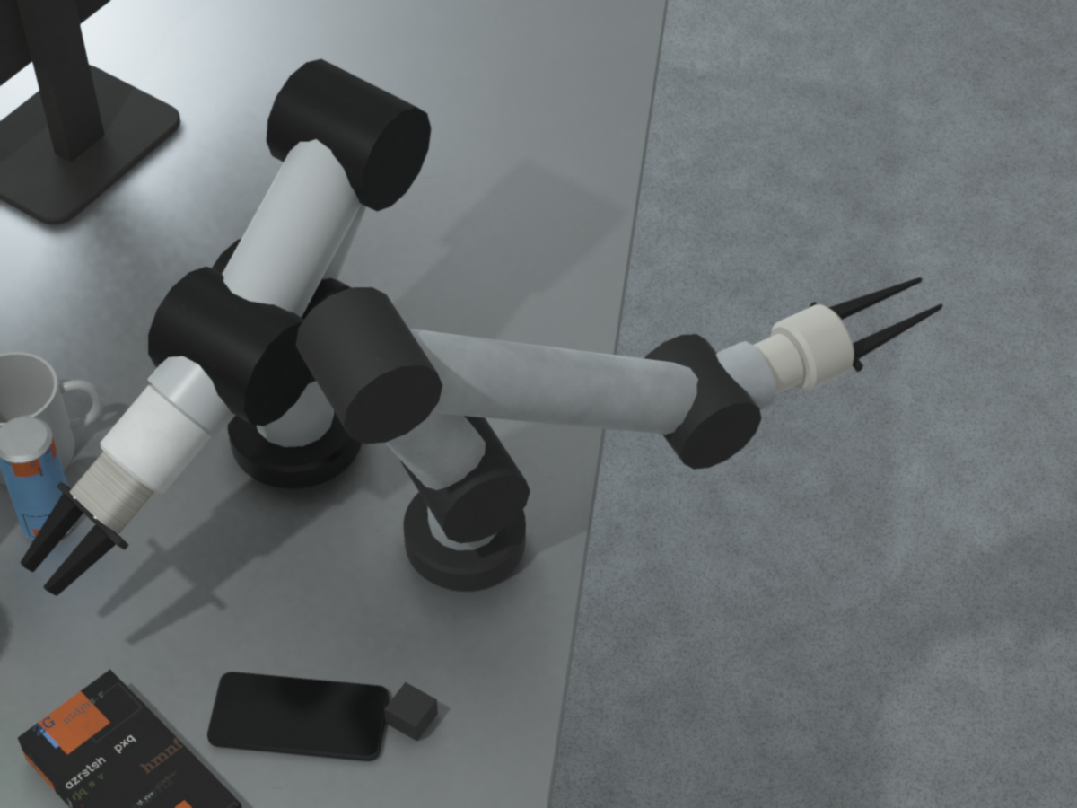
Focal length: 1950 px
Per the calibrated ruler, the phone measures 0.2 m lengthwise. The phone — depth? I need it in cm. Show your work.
Physical size ≈ 20.0 cm (given)
Edges: (213, 707), (384, 724)
Apparent size = sqrt((384 - 213)^2 + (724 - 707)^2) = 172 px
Distance from the camera = focal length * physical size / apparent size = 1950 * 20.0 / 172 = 226.7 cm
